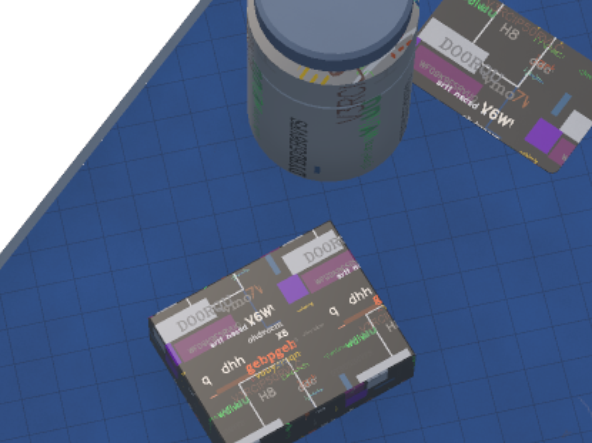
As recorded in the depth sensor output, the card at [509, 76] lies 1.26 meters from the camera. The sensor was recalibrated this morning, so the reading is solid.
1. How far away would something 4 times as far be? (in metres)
5.04
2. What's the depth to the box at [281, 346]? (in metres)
1.2
